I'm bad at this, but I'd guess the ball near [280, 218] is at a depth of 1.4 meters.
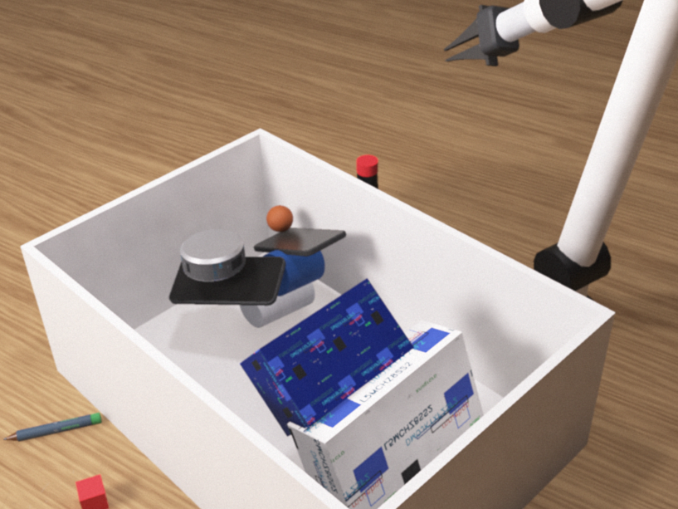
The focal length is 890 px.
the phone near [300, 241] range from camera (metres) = 1.23
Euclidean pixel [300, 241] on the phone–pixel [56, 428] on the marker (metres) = 0.404
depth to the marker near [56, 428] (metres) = 1.152
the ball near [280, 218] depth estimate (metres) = 1.289
